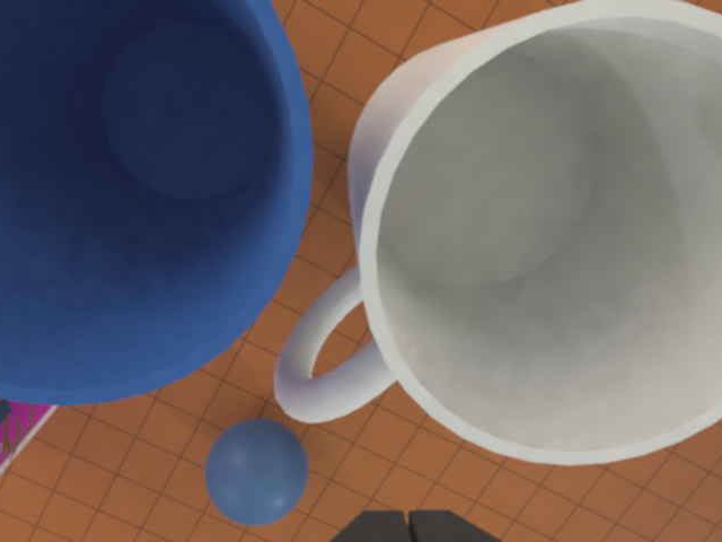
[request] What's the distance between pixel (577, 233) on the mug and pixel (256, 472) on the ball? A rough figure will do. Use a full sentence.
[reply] Measured in 3D, the distance from pixel (577, 233) on the mug to pixel (256, 472) on the ball is 13 cm.
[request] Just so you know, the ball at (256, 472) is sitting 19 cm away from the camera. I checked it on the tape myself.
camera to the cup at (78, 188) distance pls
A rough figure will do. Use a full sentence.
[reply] The cup at (78, 188) has a depth from the camera of 16 cm.
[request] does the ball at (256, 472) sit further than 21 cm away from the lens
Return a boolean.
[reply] false
